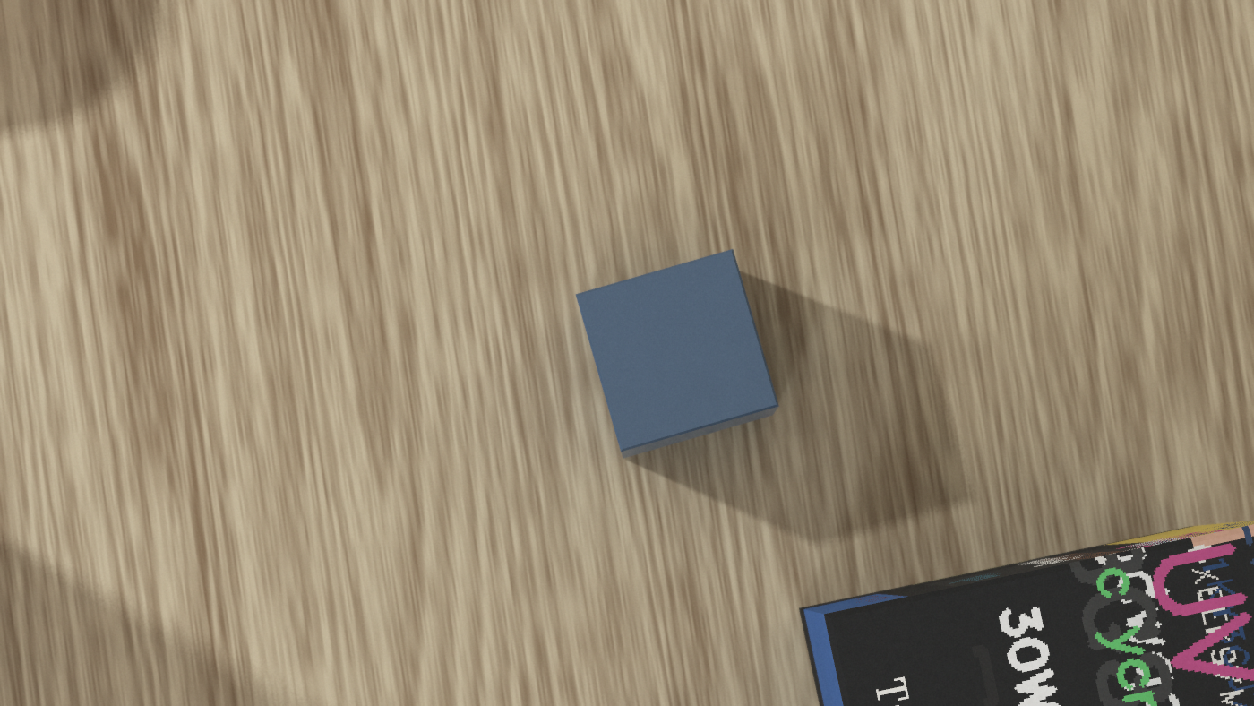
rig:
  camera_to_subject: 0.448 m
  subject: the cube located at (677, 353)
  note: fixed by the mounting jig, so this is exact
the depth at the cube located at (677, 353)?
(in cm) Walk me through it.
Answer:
Depth = 44.8 cm (given)
There's nothing to calculate: the depth is 44.8 cm.
